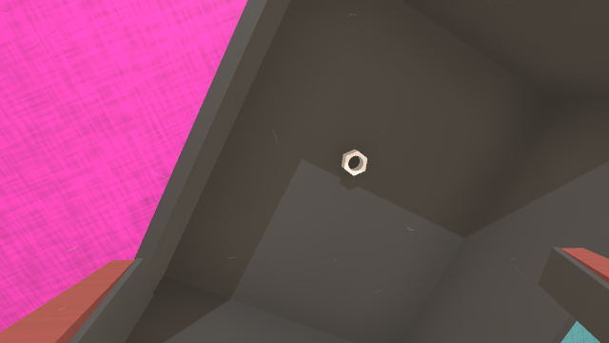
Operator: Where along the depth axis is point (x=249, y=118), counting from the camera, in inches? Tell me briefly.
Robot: 6.2 inches from the camera.
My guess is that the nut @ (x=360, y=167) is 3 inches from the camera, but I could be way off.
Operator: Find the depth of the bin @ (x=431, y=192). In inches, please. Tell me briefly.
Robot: Somewhere near 7.1 inches.
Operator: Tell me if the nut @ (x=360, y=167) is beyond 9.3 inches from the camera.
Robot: No.
